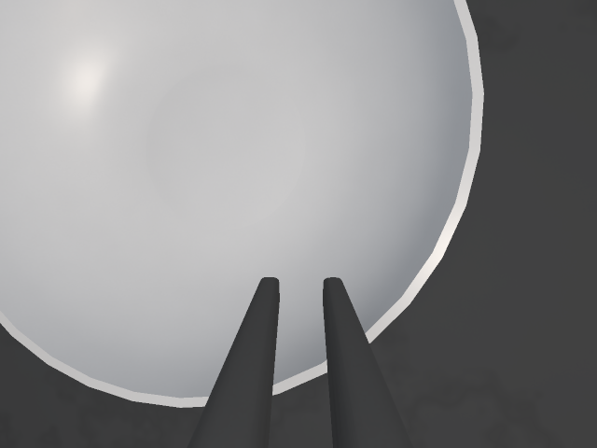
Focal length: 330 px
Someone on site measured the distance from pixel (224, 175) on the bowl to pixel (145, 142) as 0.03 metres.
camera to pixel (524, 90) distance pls 0.101 metres
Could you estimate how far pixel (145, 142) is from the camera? 0.112 metres
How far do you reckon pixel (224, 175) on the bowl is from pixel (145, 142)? 0.03 metres
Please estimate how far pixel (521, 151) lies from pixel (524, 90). 0.019 metres
